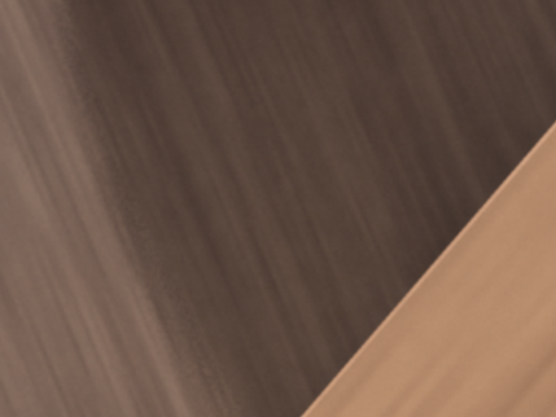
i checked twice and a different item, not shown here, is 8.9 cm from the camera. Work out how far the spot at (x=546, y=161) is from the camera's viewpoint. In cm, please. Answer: Roughly 24.7 cm from the viewpoint.
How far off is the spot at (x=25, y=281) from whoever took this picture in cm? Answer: Somewhere near 29.5 cm.
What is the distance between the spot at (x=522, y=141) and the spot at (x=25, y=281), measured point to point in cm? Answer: About 5.3 cm apart.
